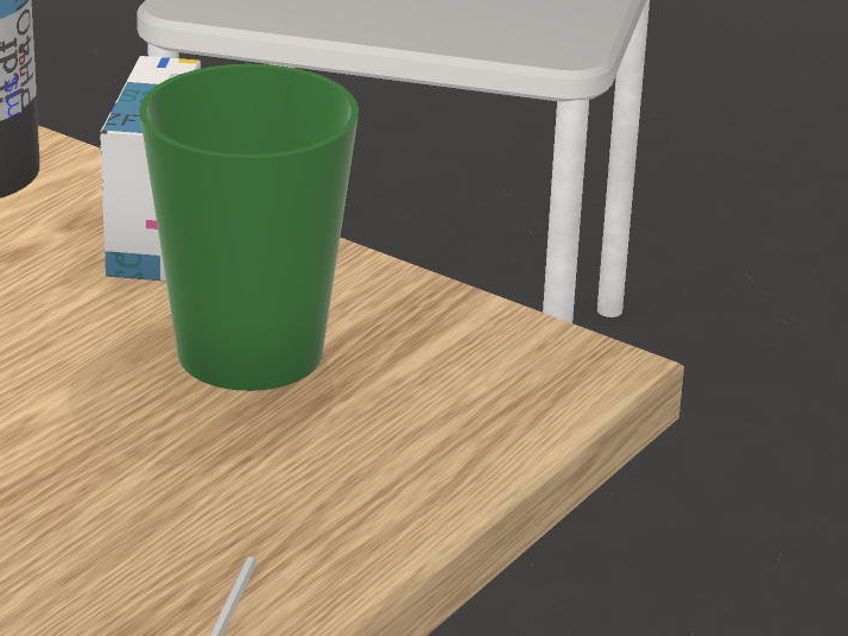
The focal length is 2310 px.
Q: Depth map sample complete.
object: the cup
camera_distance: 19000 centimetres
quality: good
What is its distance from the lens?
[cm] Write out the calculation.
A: 19000 centimetres can't be right, so I'll go by the picture.
True size ≈ 13.4 cm
Endpoints: (241, 64), (292, 383)
Apparent size = sqrt((292 - 241)^2 + (383 - 64)^2) = 323 px
Distance = focal length * true size / apparent size = 2310 * 13.4 / 323 = 95.8 cm
